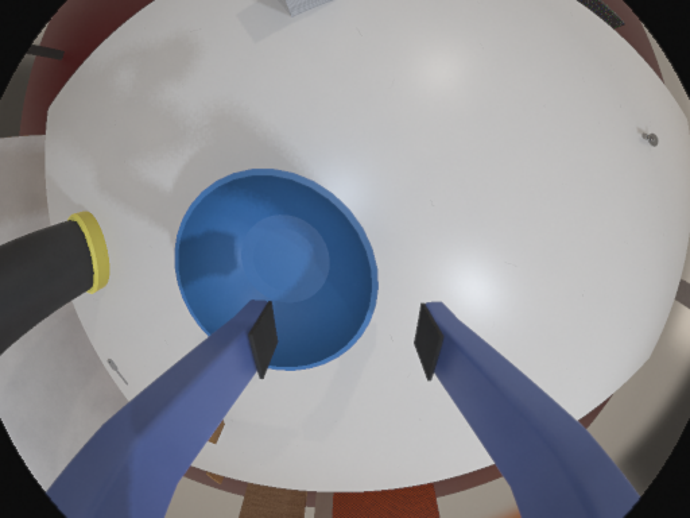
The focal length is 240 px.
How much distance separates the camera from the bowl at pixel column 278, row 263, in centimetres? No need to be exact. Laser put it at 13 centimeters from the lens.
13 centimeters
